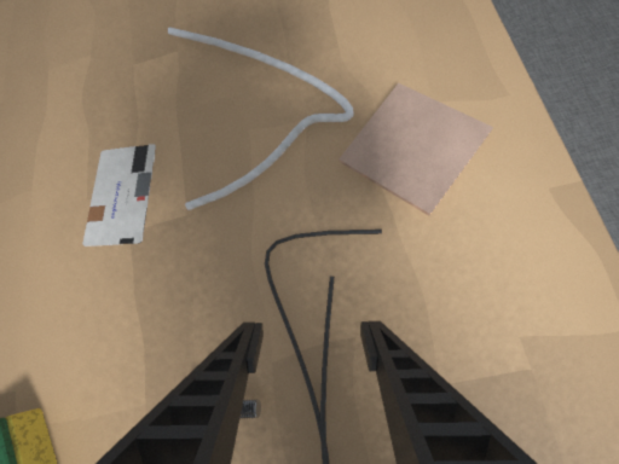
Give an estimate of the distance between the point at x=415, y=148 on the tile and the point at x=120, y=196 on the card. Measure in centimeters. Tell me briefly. roughly 23.3 cm
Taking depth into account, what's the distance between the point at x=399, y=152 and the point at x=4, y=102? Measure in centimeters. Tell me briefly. Around 39.6 cm.
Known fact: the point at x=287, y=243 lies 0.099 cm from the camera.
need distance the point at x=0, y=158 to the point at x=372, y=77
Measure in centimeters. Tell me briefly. Roughly 35.1 cm.
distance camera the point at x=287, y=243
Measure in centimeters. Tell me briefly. That 0.099 cm doesn't fit this picture. I'd estimate 21.9 cm.
